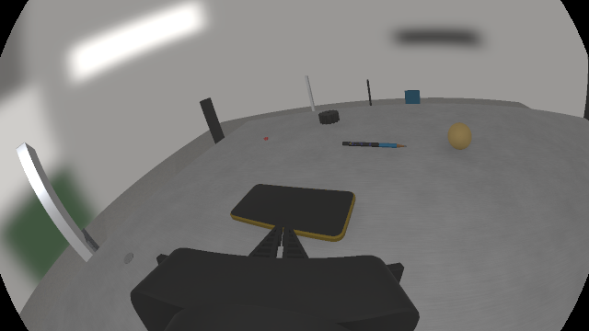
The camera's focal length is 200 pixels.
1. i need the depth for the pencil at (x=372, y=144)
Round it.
0.32 metres
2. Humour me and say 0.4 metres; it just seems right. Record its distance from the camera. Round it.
0.32 metres
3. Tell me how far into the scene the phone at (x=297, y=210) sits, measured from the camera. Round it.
0.22 metres
